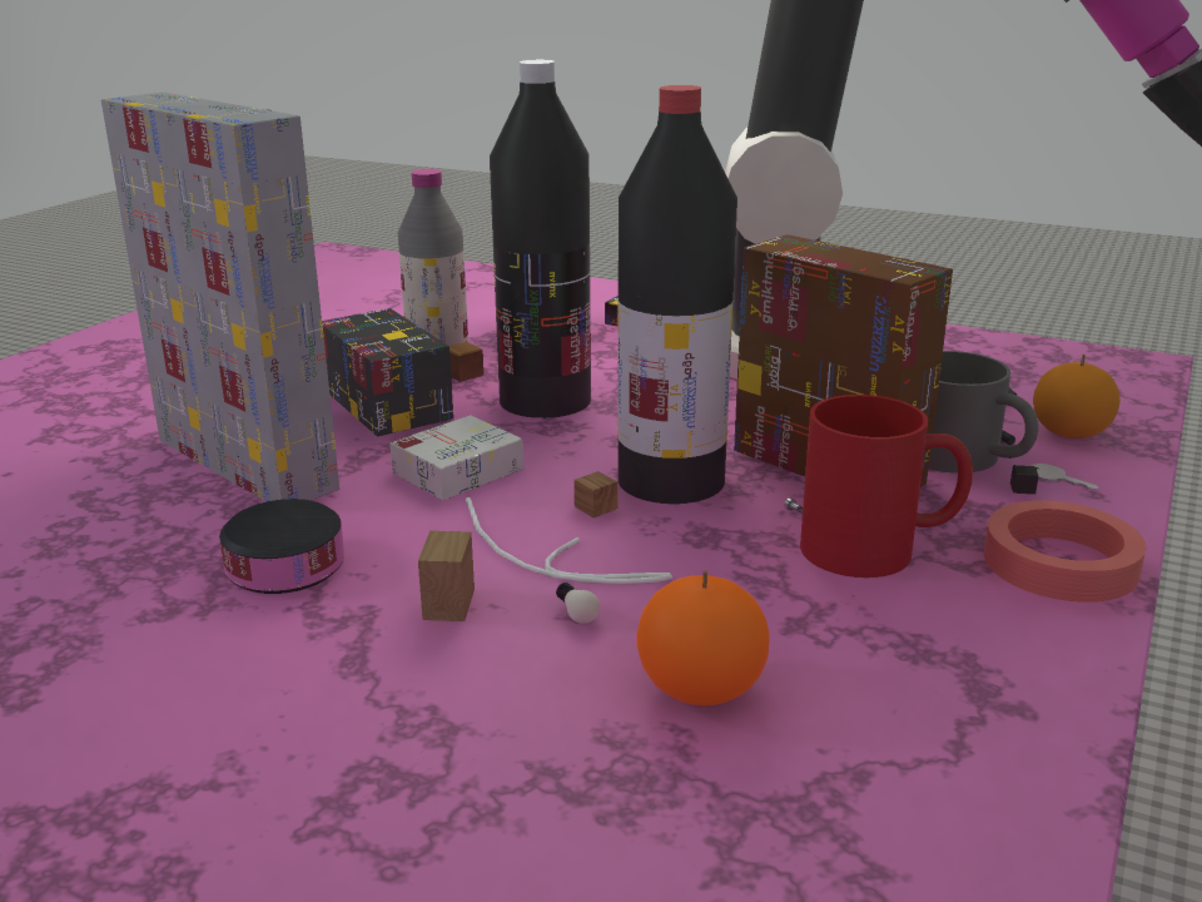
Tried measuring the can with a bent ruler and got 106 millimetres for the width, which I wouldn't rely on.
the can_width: 82 millimetres
